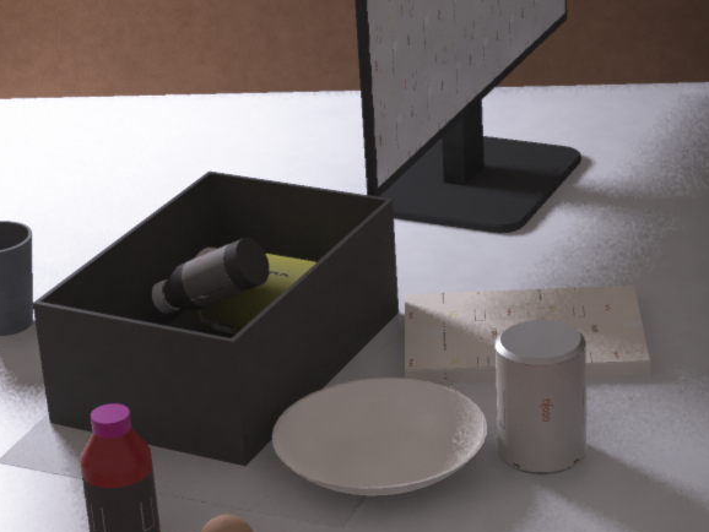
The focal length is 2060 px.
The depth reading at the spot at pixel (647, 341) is 190 cm.
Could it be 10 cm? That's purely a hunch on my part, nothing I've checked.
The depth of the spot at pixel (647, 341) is 190 cm.
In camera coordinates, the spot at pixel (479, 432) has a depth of 172 cm.
